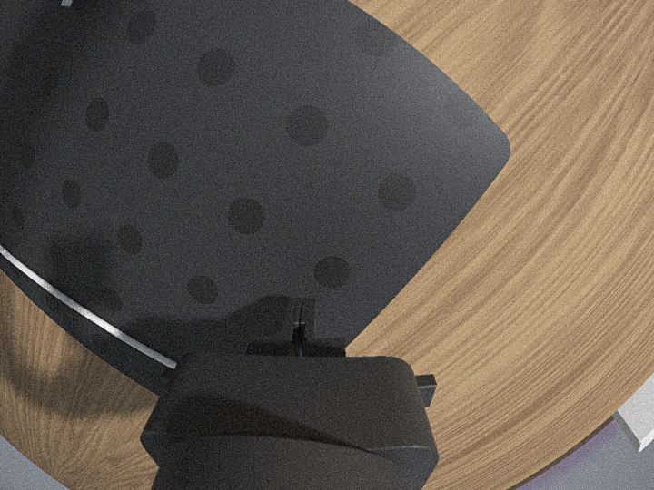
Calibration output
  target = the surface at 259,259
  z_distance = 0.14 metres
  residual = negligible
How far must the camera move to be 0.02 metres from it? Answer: 0.12 metres.
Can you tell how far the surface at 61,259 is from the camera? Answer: 0.14 metres.
